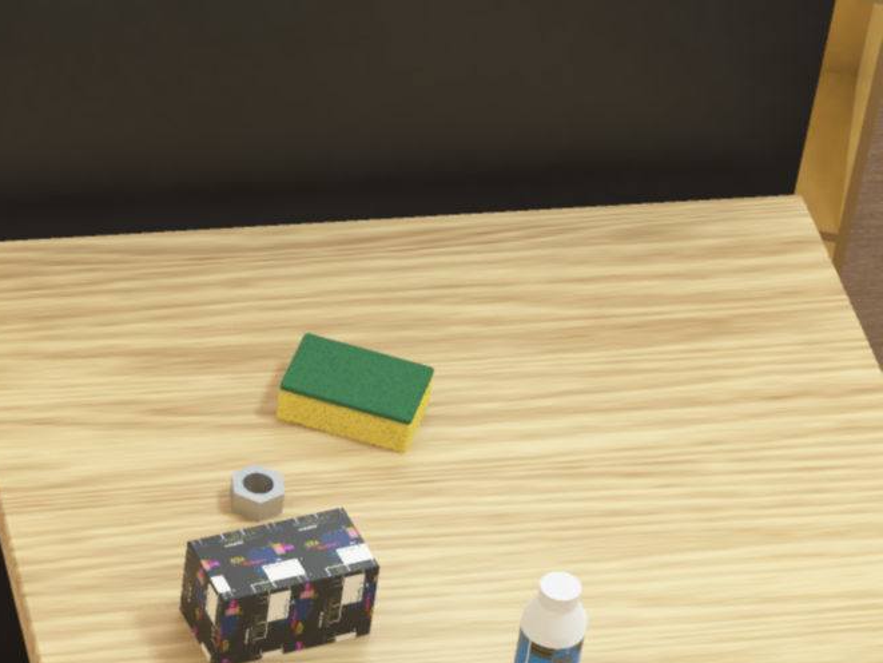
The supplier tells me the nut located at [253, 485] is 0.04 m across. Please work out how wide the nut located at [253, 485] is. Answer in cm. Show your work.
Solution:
True span = 4.0 cm, as given
No estimate is needed, so the answer is 4.0 cm.
